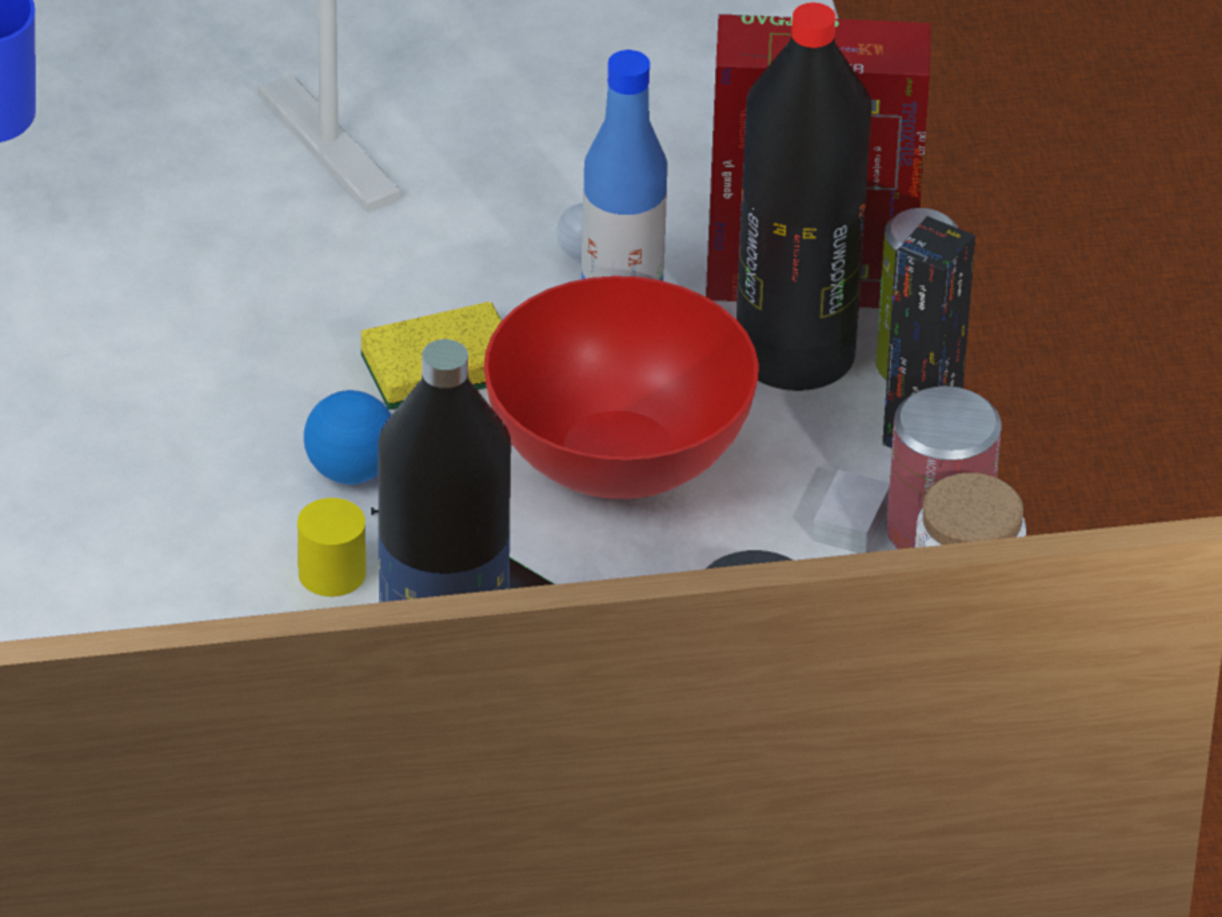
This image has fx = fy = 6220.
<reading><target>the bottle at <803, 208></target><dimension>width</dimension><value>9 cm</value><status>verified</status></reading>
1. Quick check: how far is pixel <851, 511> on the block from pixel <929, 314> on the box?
15 cm.
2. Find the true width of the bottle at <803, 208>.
9 cm.
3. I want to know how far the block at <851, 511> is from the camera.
449 cm.
